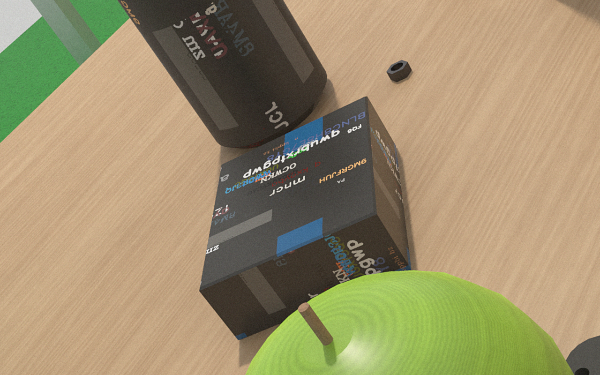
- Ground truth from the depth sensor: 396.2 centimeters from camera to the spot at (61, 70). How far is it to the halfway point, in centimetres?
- 198.1 centimeters
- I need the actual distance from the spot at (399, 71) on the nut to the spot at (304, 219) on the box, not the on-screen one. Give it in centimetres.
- roughly 13.1 centimeters
